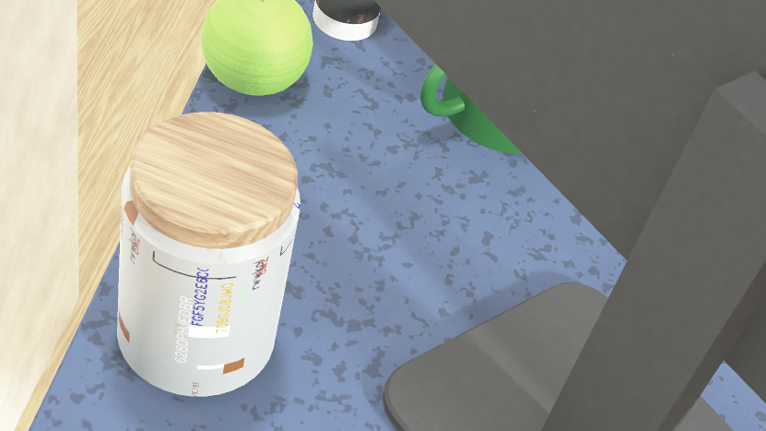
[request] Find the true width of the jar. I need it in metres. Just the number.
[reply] 0.084
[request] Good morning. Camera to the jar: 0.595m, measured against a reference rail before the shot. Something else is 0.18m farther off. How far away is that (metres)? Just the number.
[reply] 0.775
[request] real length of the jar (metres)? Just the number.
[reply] 0.153
